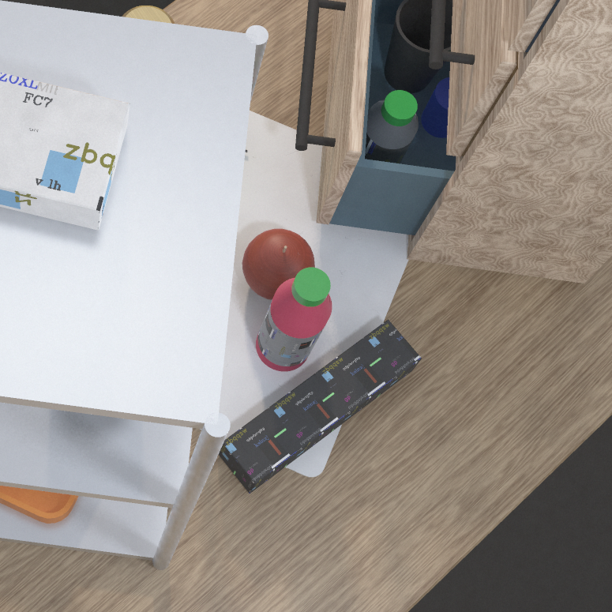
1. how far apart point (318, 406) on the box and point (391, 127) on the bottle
~10.3 inches
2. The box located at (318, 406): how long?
~7.8 inches
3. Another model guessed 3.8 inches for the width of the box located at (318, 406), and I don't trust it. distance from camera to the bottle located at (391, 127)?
~47.5 inches
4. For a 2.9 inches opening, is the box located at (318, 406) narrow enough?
yes
